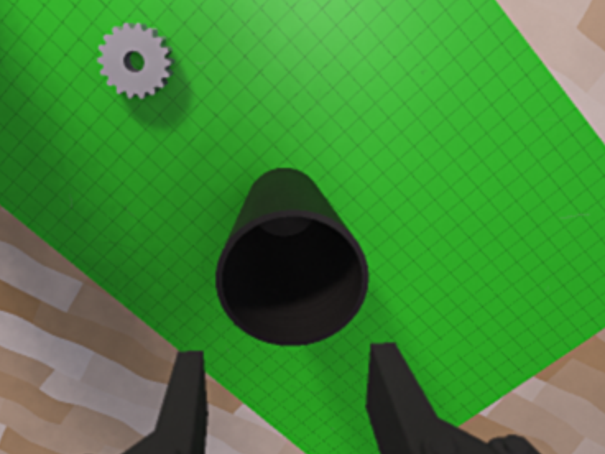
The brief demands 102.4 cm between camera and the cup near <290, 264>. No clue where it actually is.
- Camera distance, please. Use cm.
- about 29.5 cm
